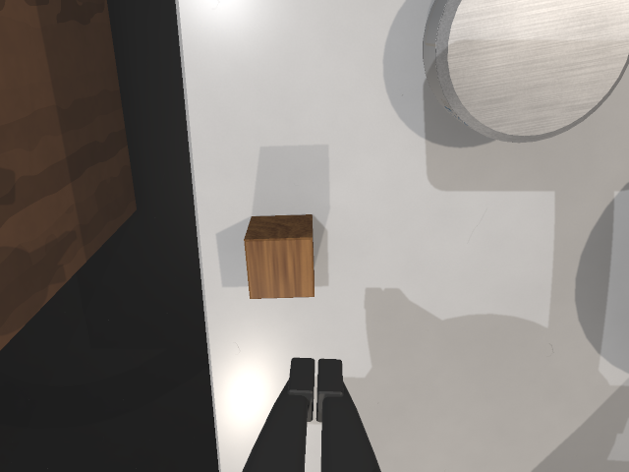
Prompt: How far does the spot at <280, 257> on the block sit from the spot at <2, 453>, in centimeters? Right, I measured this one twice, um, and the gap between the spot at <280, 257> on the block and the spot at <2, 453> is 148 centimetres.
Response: 148

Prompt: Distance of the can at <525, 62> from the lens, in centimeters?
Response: 18.2

